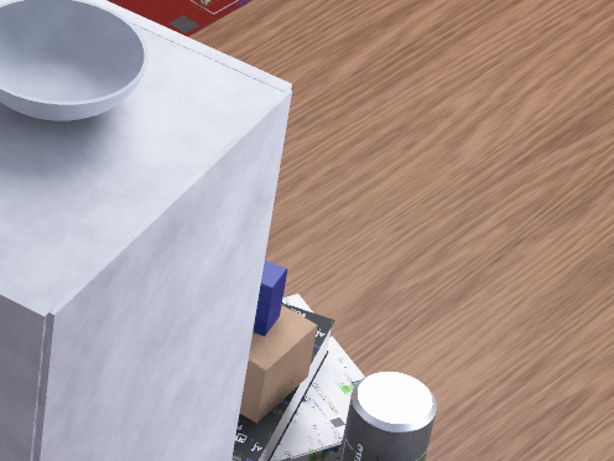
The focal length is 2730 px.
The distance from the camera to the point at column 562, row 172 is 254 cm.
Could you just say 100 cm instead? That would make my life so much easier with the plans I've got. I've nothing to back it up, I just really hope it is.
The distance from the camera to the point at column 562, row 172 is 254 cm.
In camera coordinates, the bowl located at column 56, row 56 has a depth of 176 cm.
